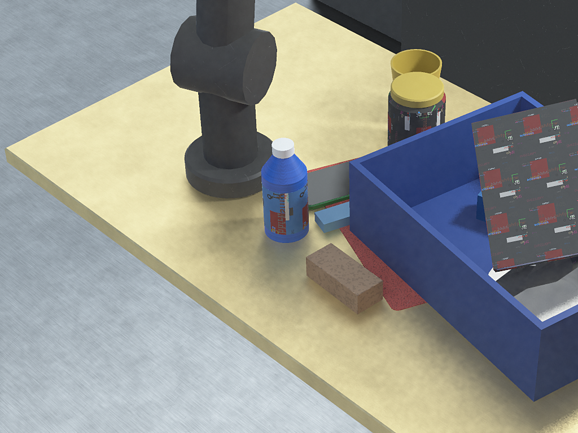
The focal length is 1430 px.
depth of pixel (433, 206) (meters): 2.04
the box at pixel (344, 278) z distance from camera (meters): 1.88
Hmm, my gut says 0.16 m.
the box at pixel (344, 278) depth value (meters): 1.88
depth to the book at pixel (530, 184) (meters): 1.83
